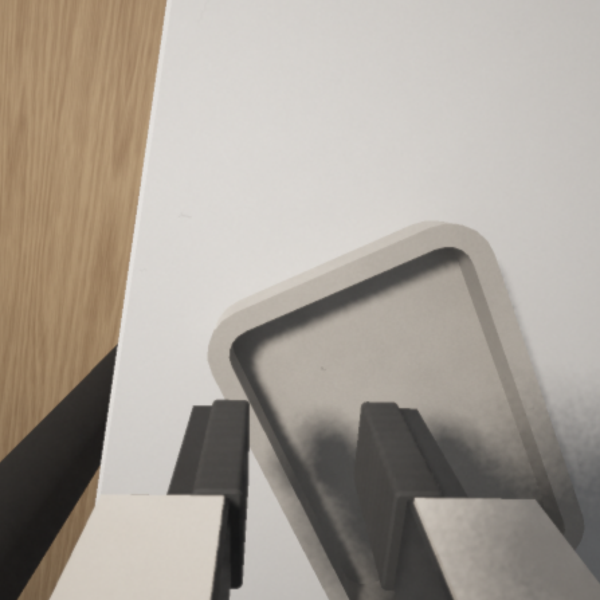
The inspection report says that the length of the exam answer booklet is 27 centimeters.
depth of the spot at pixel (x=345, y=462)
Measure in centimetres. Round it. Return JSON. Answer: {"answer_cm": 15}
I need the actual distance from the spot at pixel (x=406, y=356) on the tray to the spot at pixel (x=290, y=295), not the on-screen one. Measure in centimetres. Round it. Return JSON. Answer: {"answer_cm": 5}
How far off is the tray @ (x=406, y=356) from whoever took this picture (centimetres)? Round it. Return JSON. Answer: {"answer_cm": 14}
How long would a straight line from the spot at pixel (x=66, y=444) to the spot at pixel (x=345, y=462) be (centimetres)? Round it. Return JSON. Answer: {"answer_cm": 39}
